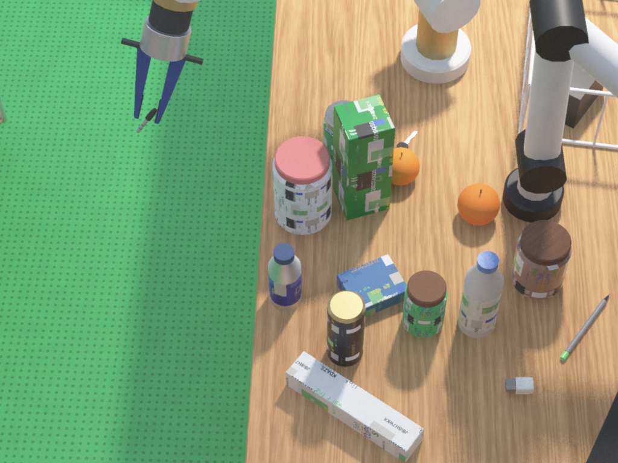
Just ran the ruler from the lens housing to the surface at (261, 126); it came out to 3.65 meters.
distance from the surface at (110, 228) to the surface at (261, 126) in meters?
0.51

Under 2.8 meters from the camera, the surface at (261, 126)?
No.

